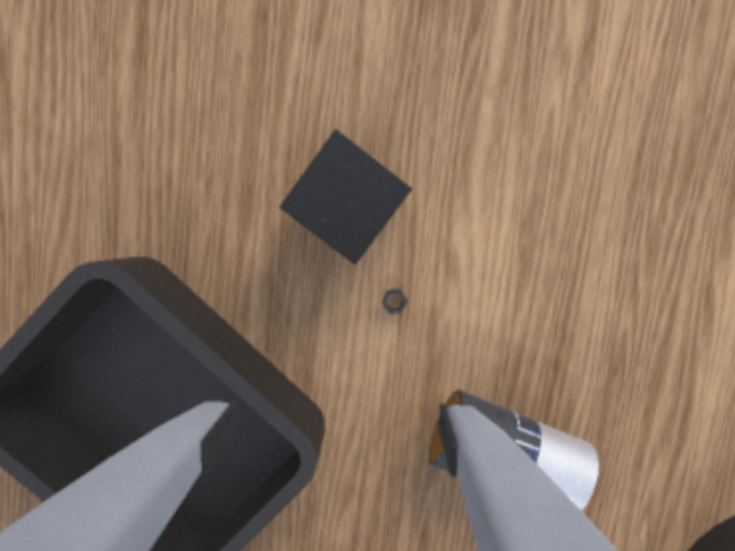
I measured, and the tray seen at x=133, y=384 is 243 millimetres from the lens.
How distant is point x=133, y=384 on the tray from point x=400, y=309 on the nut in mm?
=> 118
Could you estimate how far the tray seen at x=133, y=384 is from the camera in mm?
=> 243
